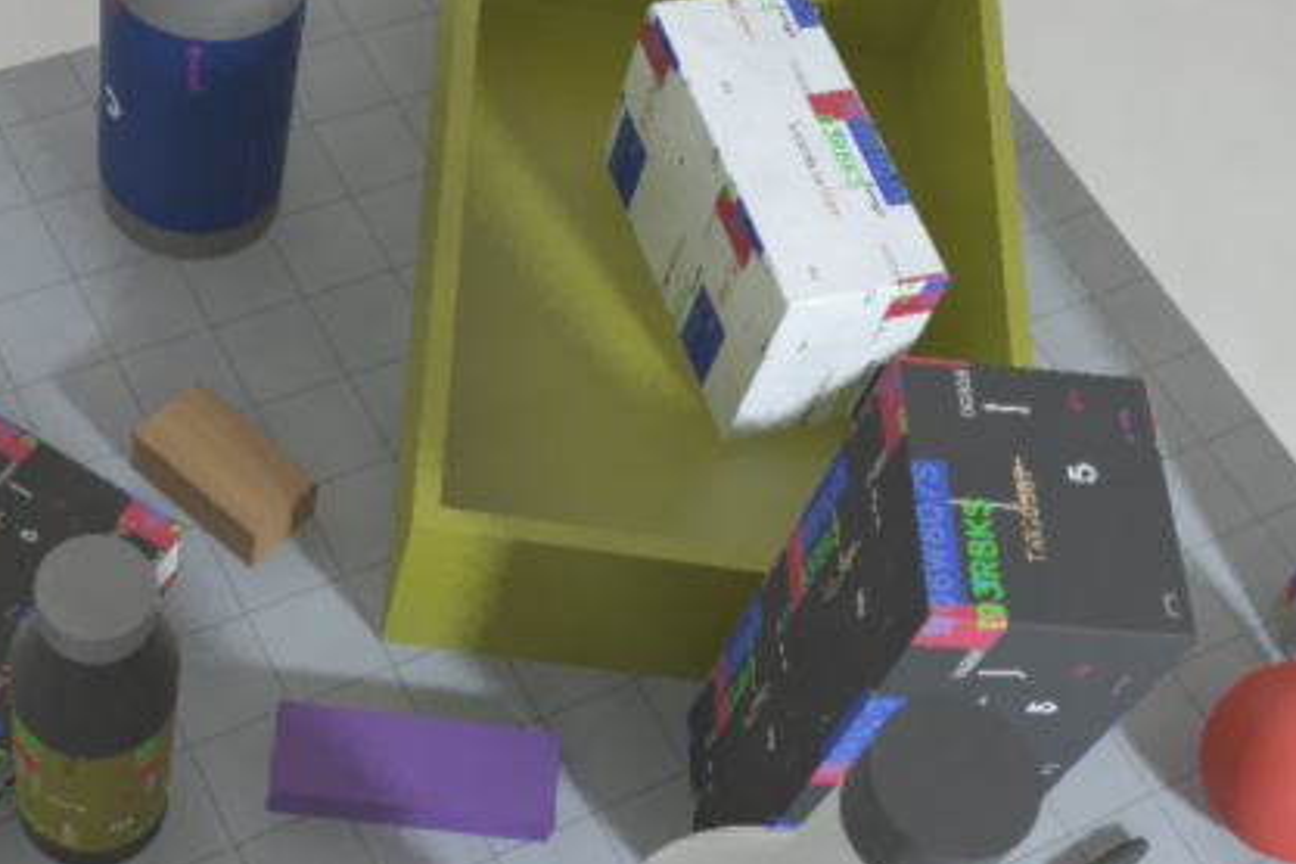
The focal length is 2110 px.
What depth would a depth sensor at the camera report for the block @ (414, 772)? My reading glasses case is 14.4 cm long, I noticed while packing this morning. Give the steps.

True span ≈ 3.3 cm
Edge pixels: (409, 824), (421, 719)
Span in the image = √((421 − 409)² + (824 − 719)²) = 106 px
Depth = focal length × true span / span in the image = 2110 × 3.3 / 106 = 65.7 cm
